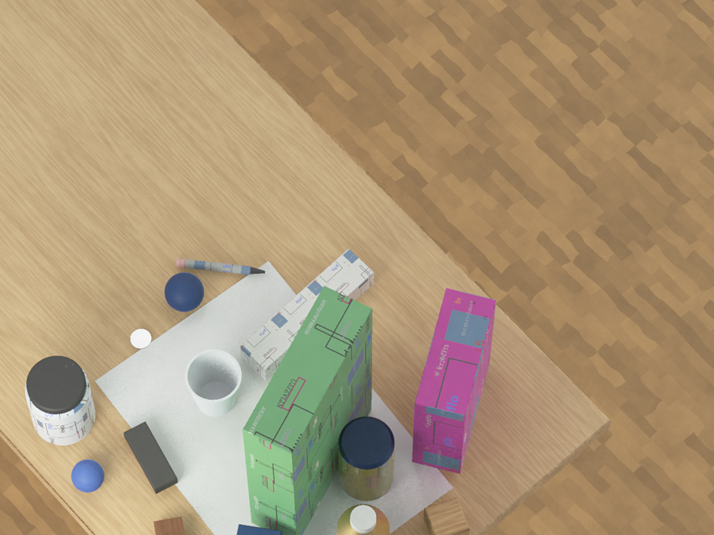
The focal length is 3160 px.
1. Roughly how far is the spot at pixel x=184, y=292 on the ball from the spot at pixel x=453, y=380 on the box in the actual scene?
0.4 metres.
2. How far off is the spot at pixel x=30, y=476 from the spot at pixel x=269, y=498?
0.87 metres.
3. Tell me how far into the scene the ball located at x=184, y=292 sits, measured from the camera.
3.85 metres.
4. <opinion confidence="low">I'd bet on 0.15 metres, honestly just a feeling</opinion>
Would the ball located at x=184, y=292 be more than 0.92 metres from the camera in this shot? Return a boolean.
True
